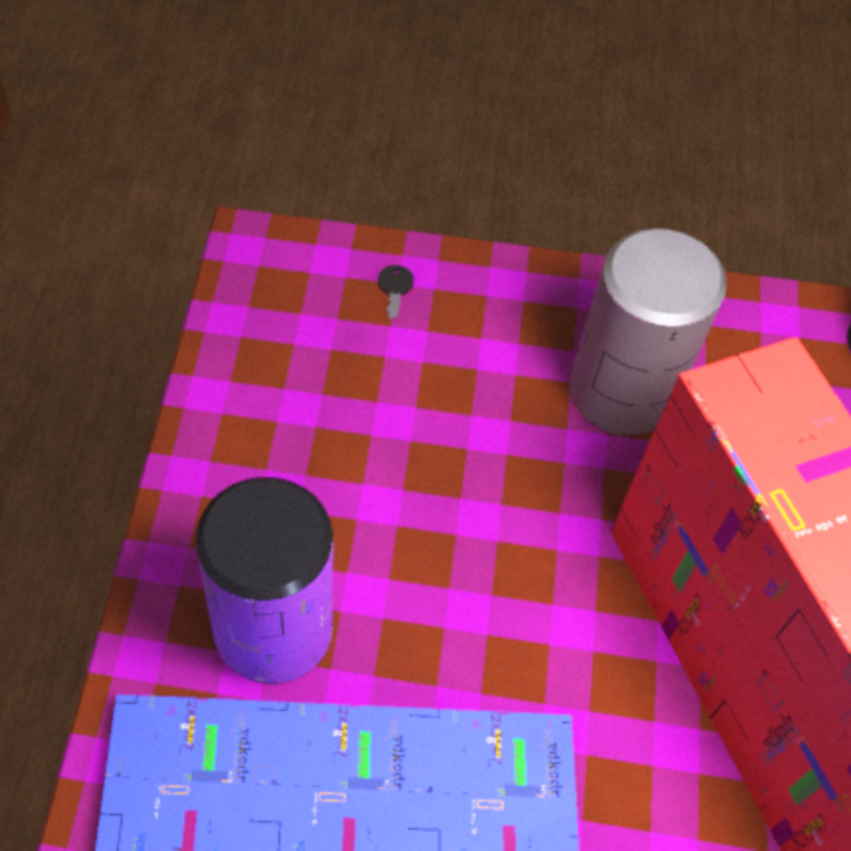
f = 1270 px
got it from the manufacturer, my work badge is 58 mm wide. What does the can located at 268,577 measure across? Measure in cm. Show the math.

Depth ≈ 60.7 cm
Opposite edges: (202, 580), (332, 580)
Apparent size = 332 − 202 = 130 px
True size = depth × apparent size / focal length = 60.7 × 130 / 1270 = 6.2 cm
